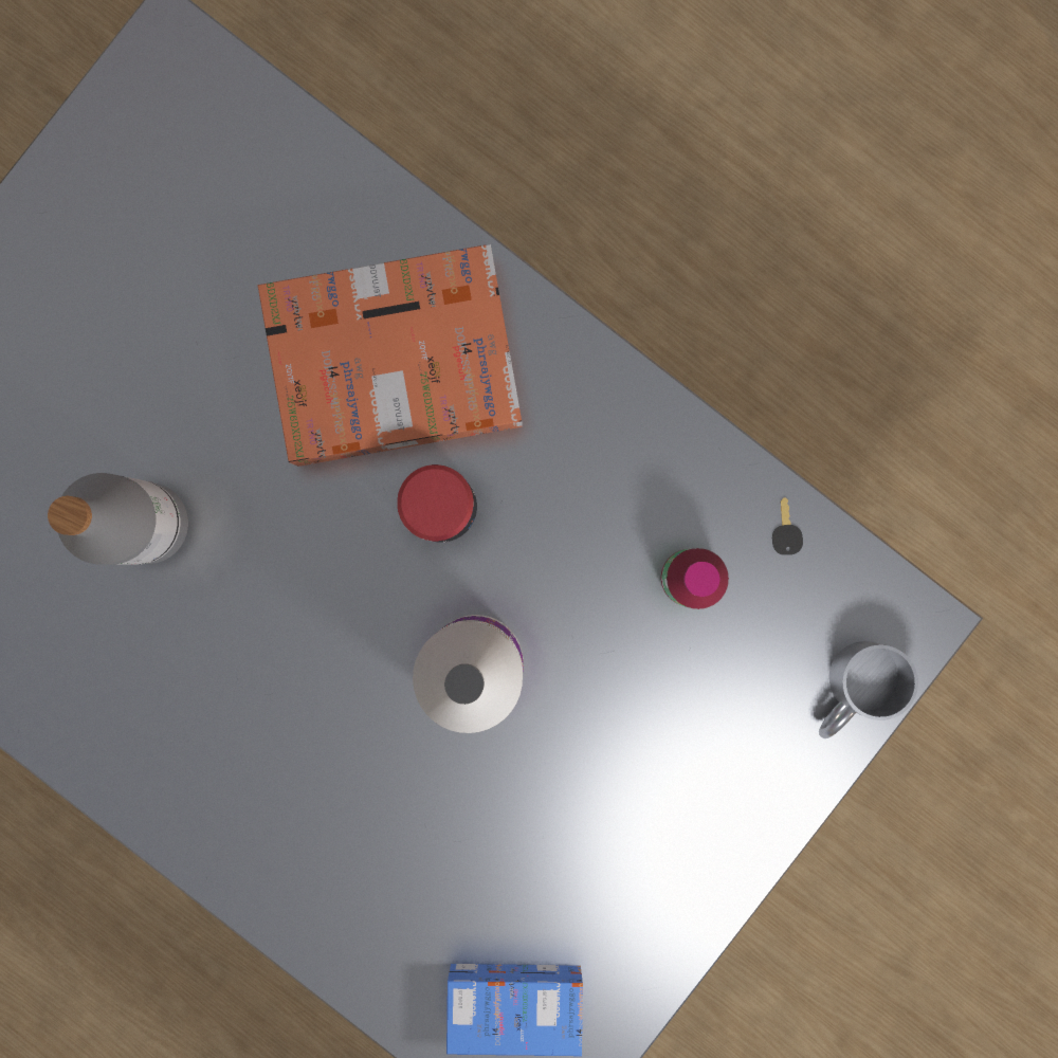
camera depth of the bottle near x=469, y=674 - 142 cm
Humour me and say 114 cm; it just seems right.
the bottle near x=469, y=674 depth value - 142 cm
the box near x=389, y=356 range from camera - 167 cm
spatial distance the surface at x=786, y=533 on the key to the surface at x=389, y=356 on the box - 40 cm
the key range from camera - 173 cm
